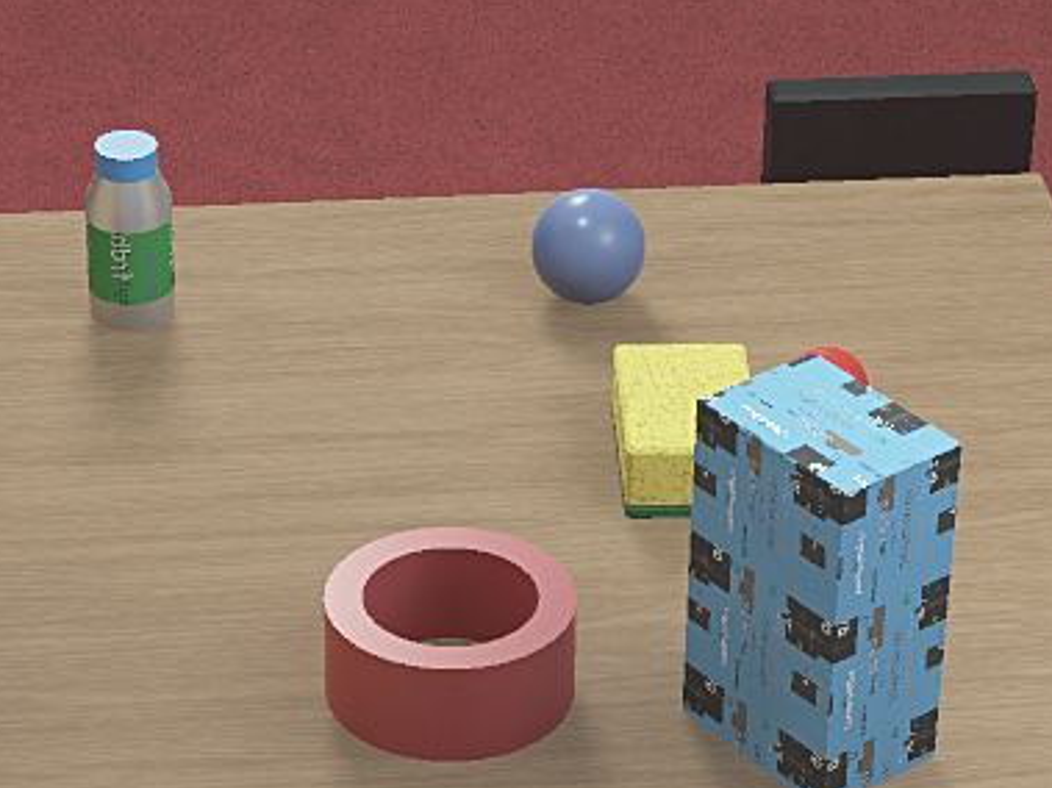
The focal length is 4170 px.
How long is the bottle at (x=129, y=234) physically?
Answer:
0.1 m
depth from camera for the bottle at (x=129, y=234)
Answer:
2.02 m
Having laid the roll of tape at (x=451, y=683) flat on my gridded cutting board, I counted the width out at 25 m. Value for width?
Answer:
It looks closer to 0.1 m, so I'd double-check that 25 m.
